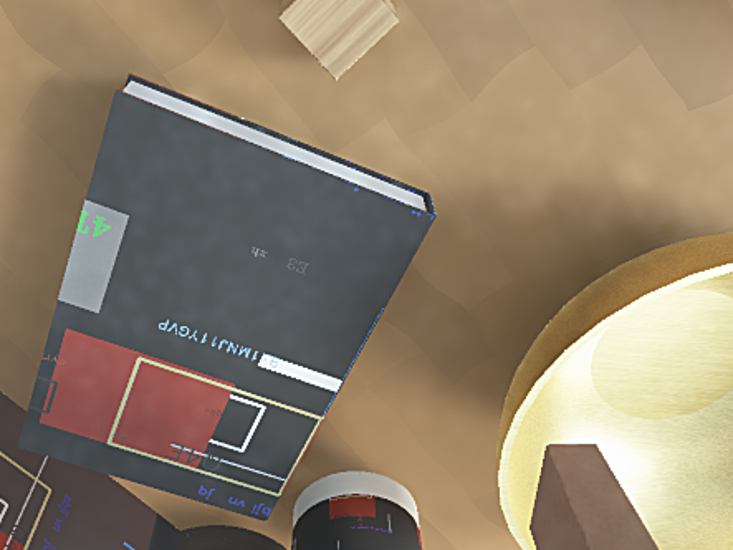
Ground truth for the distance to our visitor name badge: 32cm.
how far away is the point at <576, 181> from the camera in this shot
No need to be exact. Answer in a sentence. The range from the camera to the point at <576, 181> is 29cm.
